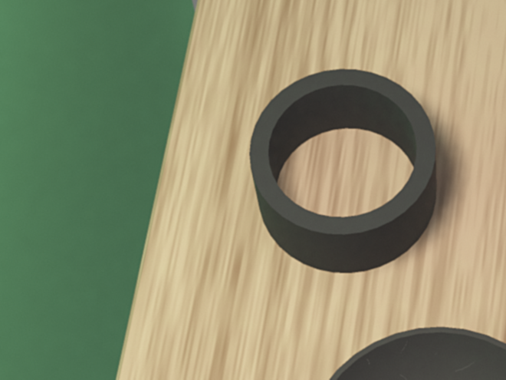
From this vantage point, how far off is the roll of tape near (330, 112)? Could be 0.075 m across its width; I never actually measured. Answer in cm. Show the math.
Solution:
Physical size: about 9.4 cm
Opposite edges: (251, 171), (435, 171)
Apparent size = 435 - 251 = 184 px
Focal length: about 1860 px
Depth = focal length * physical size / apparent size = 1860 * 9.4 / 184 = 95.0 cm
